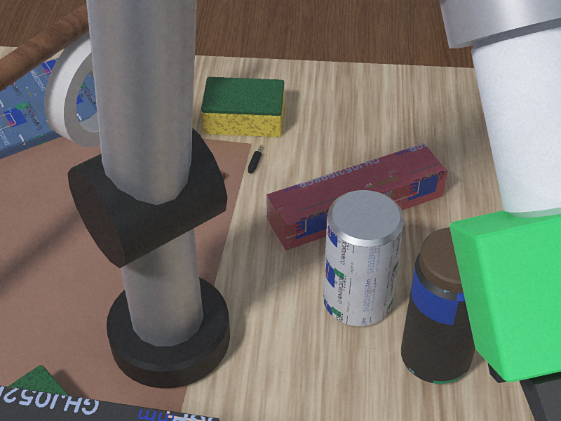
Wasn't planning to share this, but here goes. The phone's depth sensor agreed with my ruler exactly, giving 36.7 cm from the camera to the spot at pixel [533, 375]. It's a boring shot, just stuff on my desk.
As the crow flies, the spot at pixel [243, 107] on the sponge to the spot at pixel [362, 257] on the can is 31.5 cm.
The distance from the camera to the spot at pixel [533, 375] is 36.7 cm.
